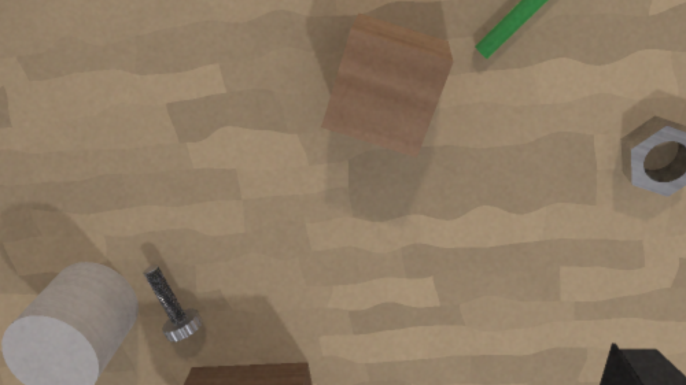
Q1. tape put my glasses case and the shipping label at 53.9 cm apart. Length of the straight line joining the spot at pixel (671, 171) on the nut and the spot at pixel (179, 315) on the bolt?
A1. Approximately 16.8 cm

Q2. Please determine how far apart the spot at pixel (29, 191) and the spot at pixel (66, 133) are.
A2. Approximately 2.8 cm

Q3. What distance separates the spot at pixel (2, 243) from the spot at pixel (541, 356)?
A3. Approximately 20.2 cm

